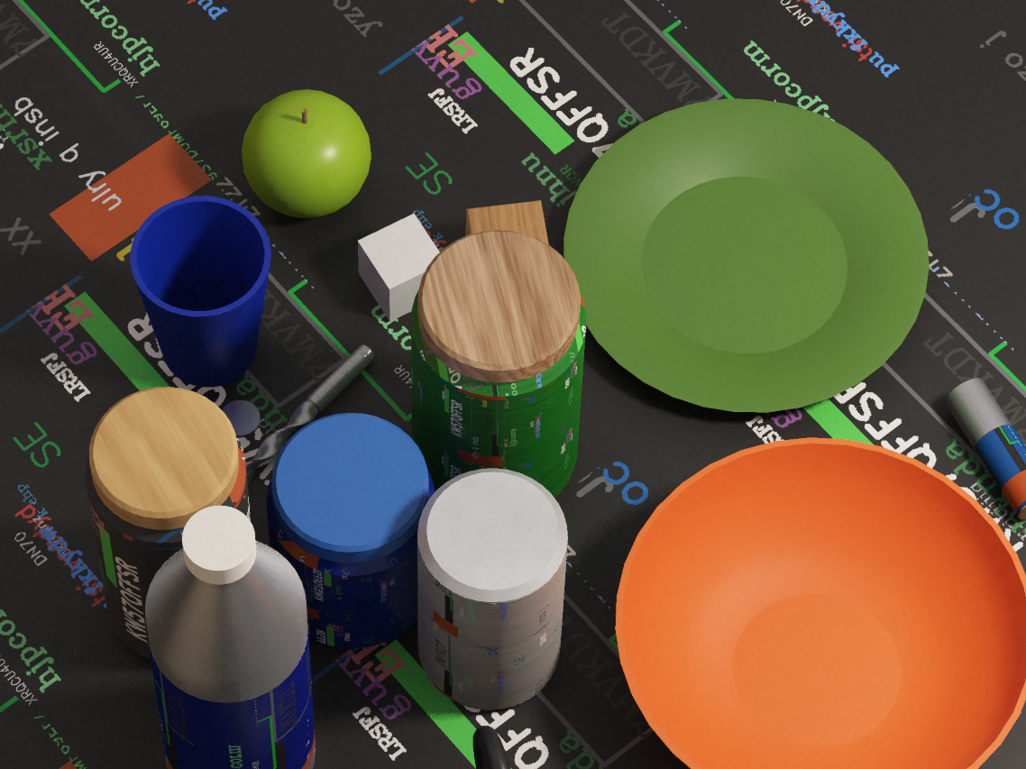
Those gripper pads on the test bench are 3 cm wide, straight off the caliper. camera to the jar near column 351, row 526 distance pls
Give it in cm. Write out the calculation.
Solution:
Real size: about 6.8 cm
Endpoints: (268, 519), (417, 539)
Size in the image = sqrt((417 - 268)^2 + (539 - 519)^2) = 150 px
Focal length: about 3980 px
Distance = focal length * real size / size in the image = 3980 * 6.8 / 150 = 180.4 cm
